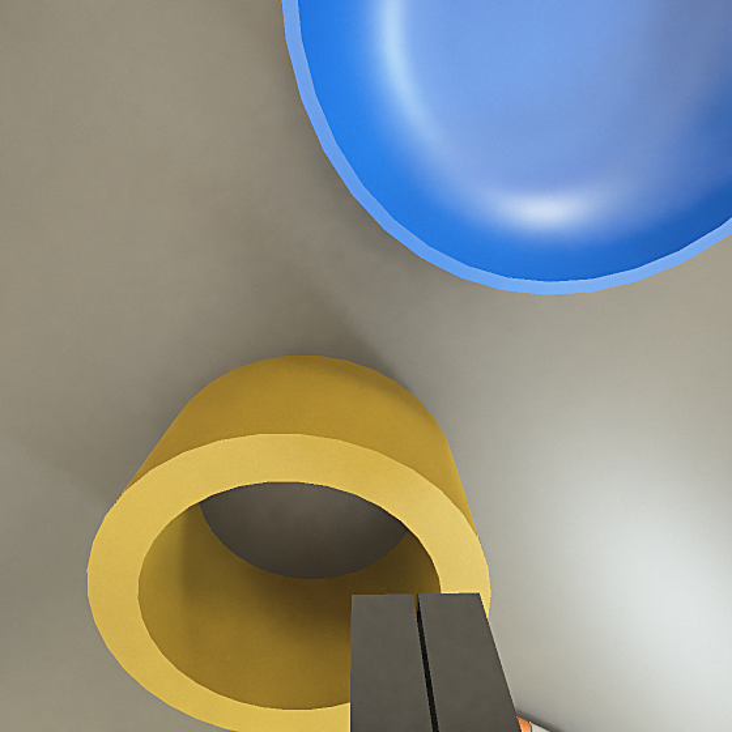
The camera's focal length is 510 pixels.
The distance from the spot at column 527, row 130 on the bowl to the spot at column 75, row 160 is 11.7 centimetres.
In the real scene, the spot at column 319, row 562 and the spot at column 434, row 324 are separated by 9.7 centimetres, point to point.
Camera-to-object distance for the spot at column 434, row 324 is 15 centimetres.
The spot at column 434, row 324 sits 15 centimetres from the camera.
